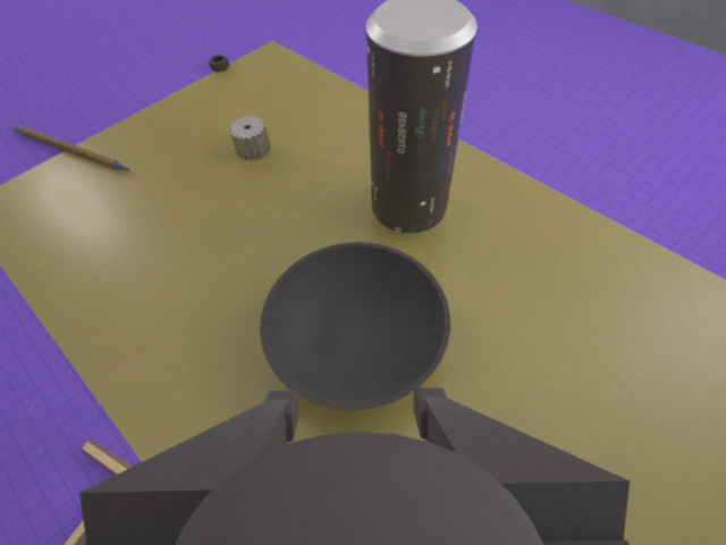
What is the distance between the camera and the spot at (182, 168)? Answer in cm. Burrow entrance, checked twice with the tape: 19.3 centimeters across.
~36 centimeters.

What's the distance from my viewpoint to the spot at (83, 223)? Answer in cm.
~33 centimeters.

